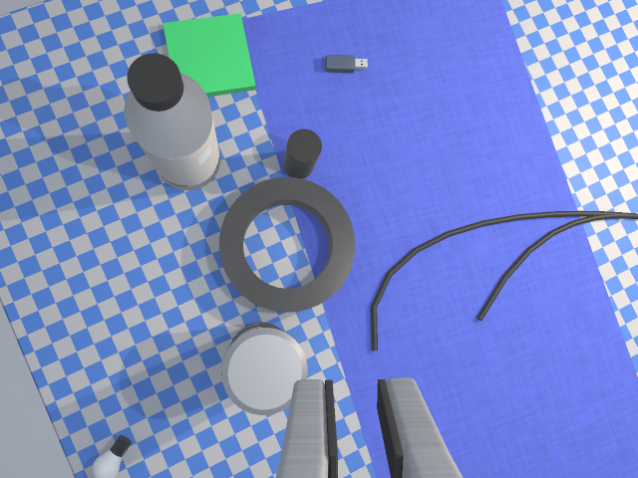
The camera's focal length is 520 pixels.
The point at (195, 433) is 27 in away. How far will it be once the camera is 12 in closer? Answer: 15 in
